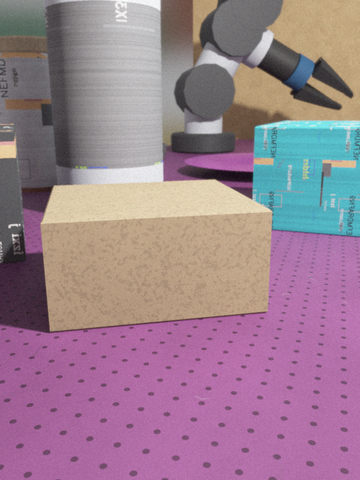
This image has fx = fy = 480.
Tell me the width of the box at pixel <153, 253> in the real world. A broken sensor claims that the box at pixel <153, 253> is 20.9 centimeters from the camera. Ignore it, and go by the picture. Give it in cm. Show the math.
Distance ≈ 18.7 cm
Edge pixels: (43, 259), (270, 239)
Span in pixels = √((270 − 43)² + (259 − 239)²) = 228 px
Real span = distance × span in pixels ÷ focal length = 18.7 × 228 ÷ 480 = 8.9 cm
